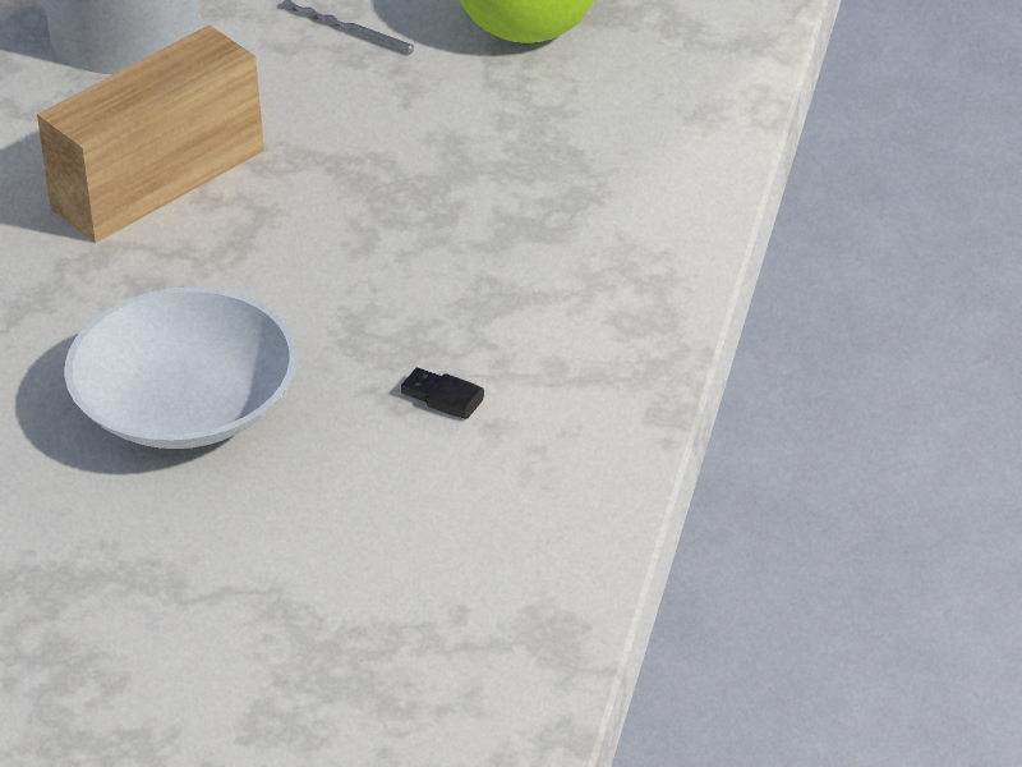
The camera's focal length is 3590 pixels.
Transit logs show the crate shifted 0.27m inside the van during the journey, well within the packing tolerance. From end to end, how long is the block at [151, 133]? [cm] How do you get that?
Depth ≈ 145.7 cm
Endpoints: (47, 188), (257, 79)
Apparent span = √((257 − 47)² + (188 − 79)²) = 237 px
Actual span = depth × apparent span / focal length = 145.7 × 237 / 3590 = 9.6 cm
